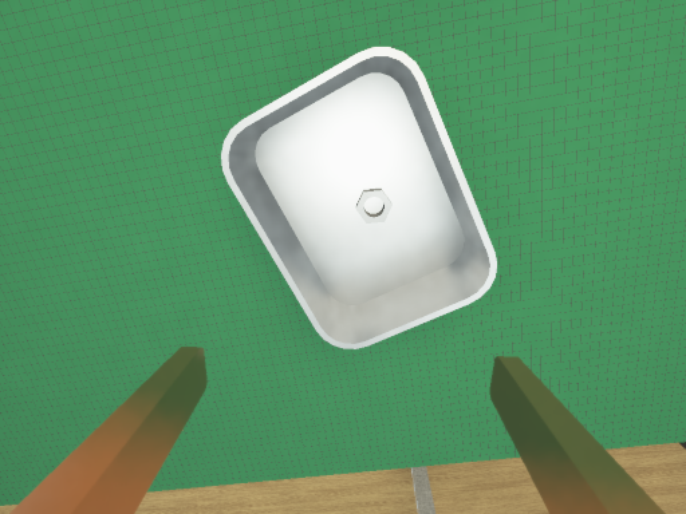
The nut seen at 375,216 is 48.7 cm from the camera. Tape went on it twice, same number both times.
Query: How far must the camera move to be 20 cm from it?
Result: That comes to 28.7 cm.
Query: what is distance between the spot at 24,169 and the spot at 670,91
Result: I get 84.2 cm.
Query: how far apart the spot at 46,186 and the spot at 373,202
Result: Straight line: 45.7 cm.
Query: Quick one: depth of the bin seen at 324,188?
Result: That's 49.5 cm.
